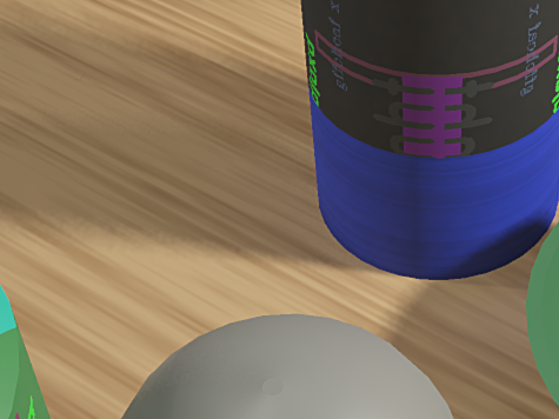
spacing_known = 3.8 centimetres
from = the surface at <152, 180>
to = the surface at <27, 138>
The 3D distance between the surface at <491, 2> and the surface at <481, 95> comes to 2.3 centimetres.
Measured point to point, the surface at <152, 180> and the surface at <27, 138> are 3.8 centimetres apart.
